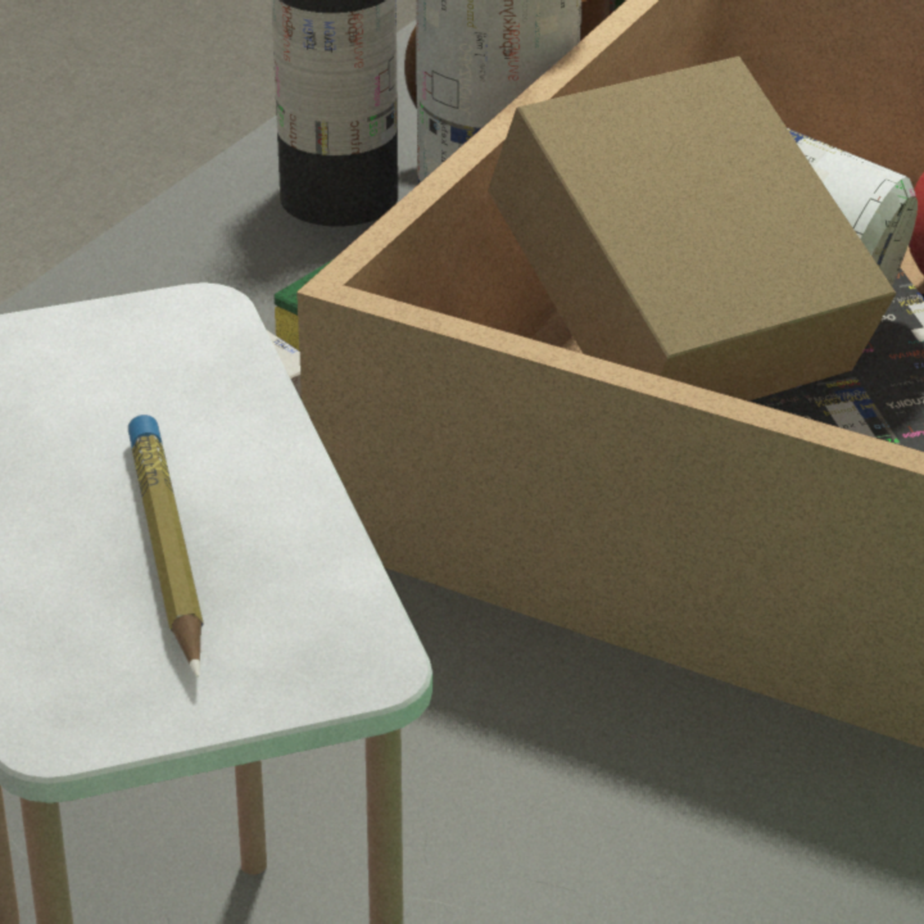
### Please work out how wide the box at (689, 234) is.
116mm.

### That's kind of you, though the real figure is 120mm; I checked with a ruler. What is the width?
120mm.

